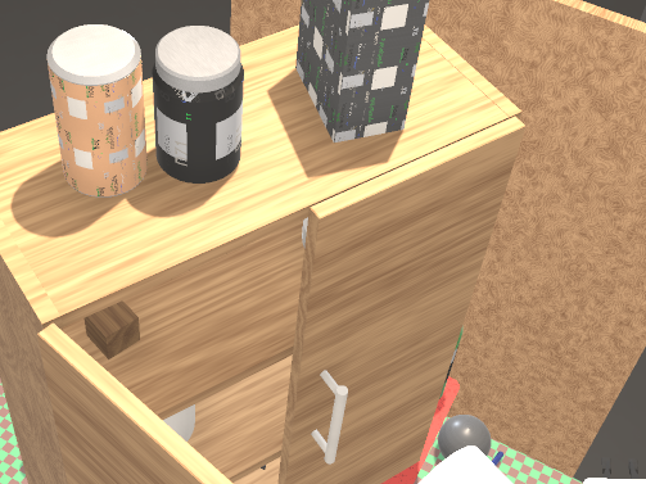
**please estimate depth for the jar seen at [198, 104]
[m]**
Somewhere near 0.75 m.

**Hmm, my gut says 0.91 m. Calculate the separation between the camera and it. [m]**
I'd say 0.75 m.

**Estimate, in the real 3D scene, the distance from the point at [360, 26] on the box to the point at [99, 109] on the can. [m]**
That's roughly 0.2 m.

